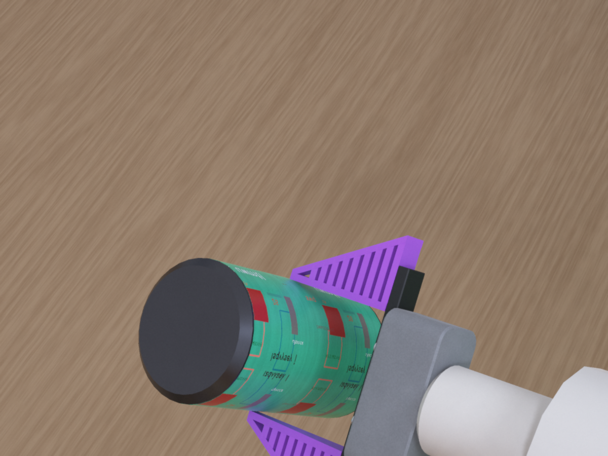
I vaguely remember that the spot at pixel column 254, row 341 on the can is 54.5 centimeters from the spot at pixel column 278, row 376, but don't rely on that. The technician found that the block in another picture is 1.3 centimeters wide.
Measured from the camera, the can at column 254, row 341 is 54.3 centimeters away.
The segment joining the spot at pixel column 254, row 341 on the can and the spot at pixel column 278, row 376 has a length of 3 centimeters.
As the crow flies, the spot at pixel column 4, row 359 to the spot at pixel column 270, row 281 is 145.3 centimeters.
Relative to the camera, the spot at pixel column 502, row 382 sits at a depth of 52.9 centimeters.
